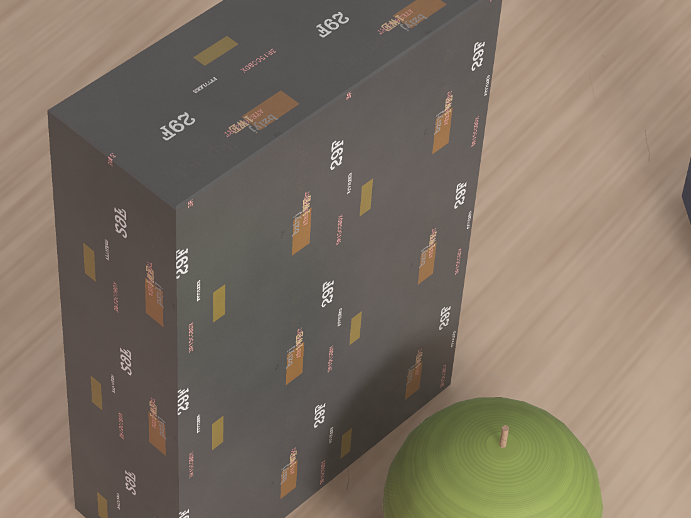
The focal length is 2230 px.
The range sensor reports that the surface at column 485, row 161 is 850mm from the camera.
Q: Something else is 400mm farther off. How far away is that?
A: That comes to 1250mm.
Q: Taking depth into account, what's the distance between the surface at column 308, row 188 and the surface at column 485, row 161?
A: I get 238mm.
